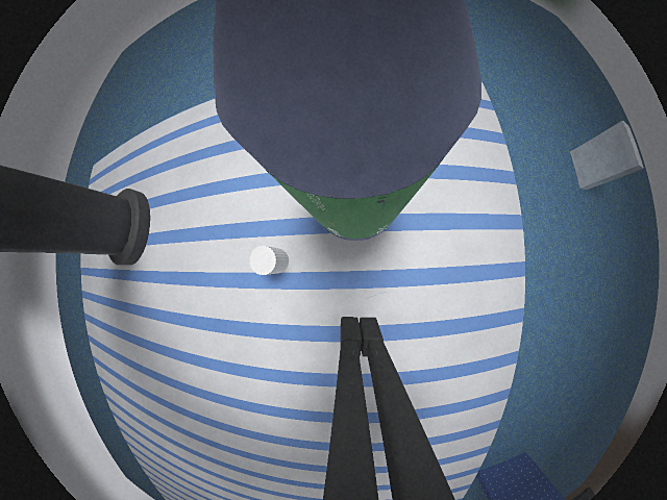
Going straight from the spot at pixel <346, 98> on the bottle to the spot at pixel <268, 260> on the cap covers 0.125 m.
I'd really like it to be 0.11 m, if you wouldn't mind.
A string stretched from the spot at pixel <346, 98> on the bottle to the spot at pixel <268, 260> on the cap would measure 0.125 m.
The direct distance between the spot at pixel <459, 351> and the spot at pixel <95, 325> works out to 0.493 m.
